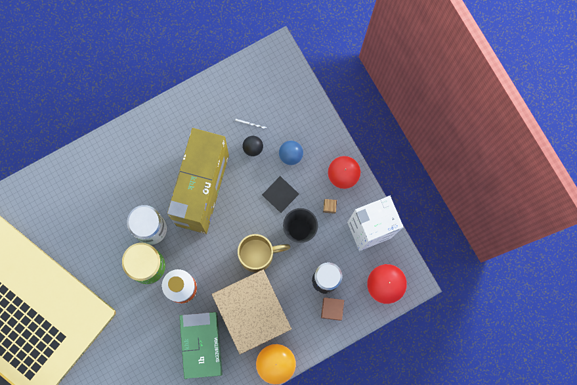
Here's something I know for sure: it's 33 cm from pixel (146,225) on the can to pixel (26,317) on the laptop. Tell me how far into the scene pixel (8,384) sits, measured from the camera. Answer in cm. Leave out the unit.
205
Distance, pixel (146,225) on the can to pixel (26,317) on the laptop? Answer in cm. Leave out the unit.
33
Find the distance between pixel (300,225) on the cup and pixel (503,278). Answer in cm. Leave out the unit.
92
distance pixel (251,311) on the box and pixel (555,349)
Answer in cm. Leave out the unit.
115
